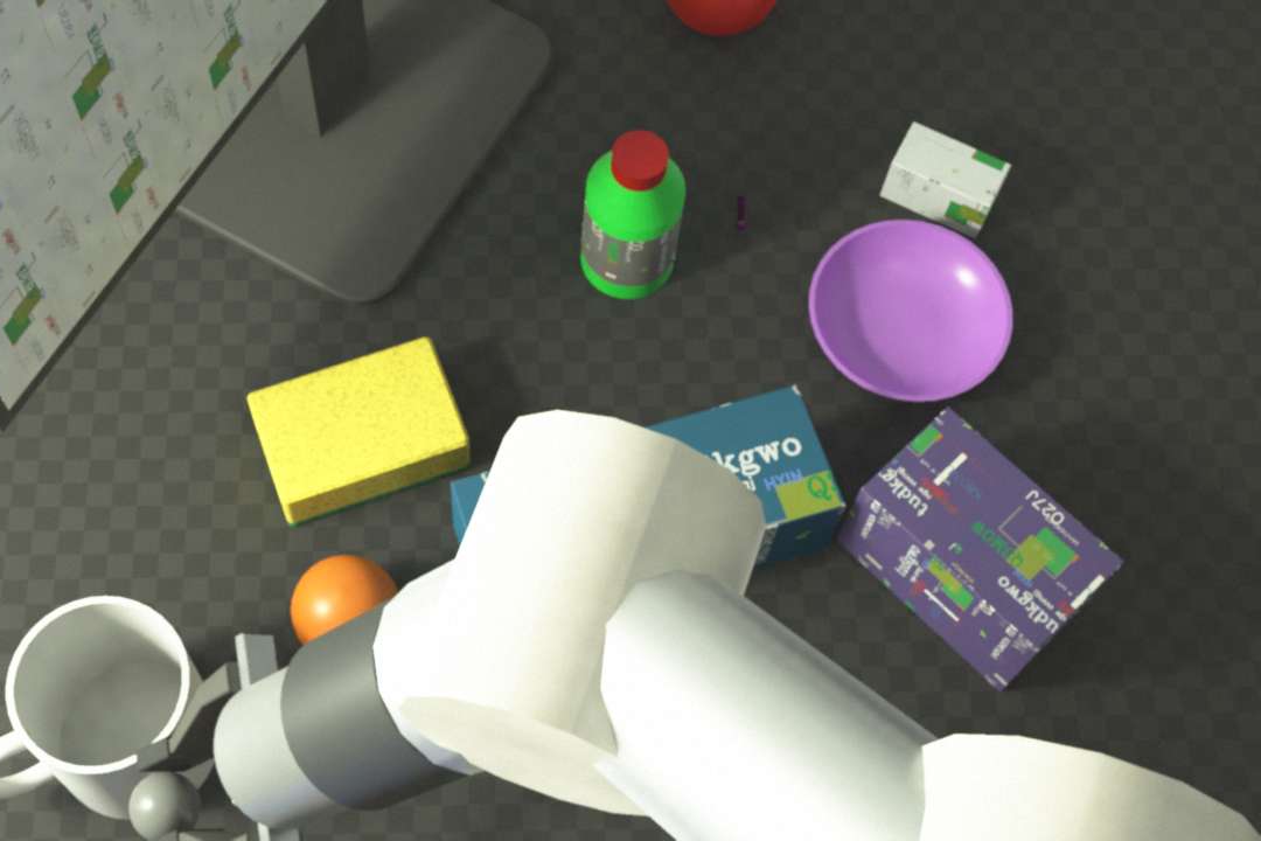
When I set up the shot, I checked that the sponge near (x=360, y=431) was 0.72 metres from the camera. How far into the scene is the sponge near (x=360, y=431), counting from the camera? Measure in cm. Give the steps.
Distance = 72.0 cm (from the question)
There's nothing to calculate: the depth is 72.0 cm.
